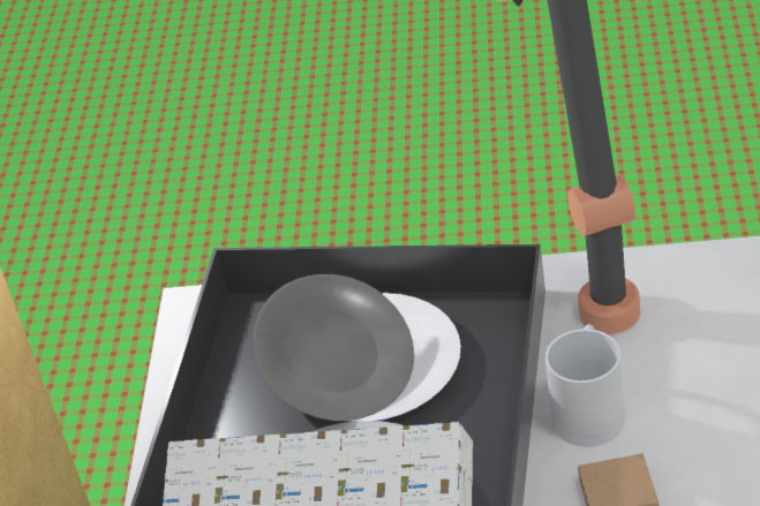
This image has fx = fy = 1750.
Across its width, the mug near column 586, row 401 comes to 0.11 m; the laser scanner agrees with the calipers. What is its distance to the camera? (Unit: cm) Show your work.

Real span ~ 11.0 cm (given)
Endpoints: (549, 390), (622, 382)
Span in pixels = sqrt((622 - 549)**2 + (390 - 382)**2) = 73 px
Distance = focal length * real span / span in pixels = 1750 * 11.0 / 73 = 263.7 cm
